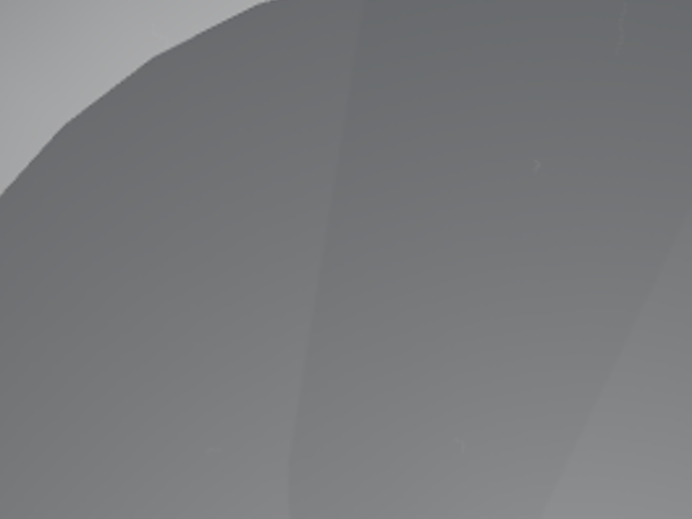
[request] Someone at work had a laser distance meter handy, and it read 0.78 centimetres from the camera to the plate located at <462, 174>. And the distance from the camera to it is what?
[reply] That 0.78 centimetres doesn't fit this picture. I'd estimate 13.2 centimetres.
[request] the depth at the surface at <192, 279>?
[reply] 13.6 centimetres
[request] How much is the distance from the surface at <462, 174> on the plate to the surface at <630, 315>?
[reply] 2 centimetres
